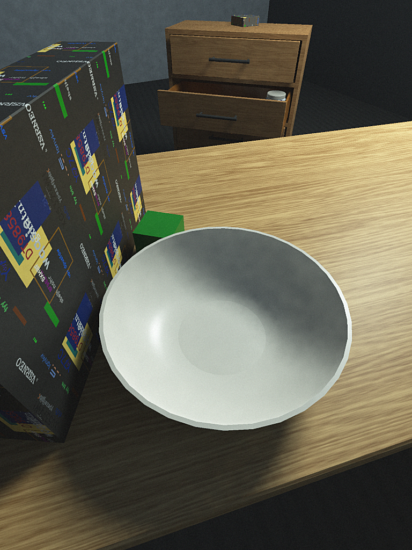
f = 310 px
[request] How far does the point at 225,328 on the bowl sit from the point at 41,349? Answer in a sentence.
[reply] Between the point at 225,328 on the bowl and the point at 41,349, the distance is 15.5 centimetres.
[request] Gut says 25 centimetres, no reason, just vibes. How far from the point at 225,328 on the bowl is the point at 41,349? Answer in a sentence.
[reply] The Euclidean distance from the point at 225,328 on the bowl to the point at 41,349 measures 15.5 centimetres.
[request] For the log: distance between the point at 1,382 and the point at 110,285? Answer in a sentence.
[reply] Between the point at 1,382 and the point at 110,285, the distance is 11.7 centimetres.
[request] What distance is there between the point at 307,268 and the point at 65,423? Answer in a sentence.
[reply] Between the point at 307,268 and the point at 65,423, the distance is 23.5 centimetres.
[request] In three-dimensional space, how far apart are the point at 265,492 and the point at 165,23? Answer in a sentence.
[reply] A string stretched from the point at 265,492 to the point at 165,23 would measure 391.4 centimetres.
